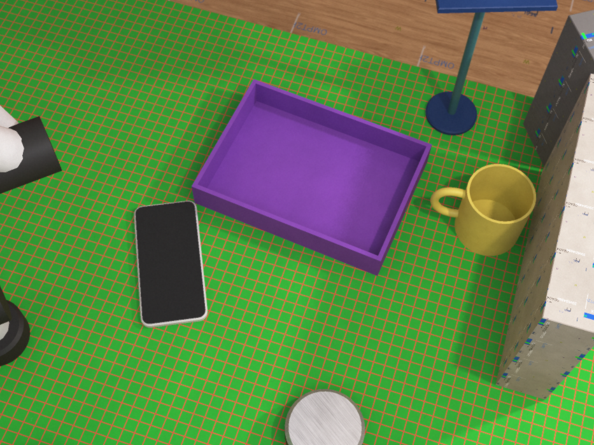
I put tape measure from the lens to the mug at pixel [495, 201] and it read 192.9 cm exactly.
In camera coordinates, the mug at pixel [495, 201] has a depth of 192.9 cm.
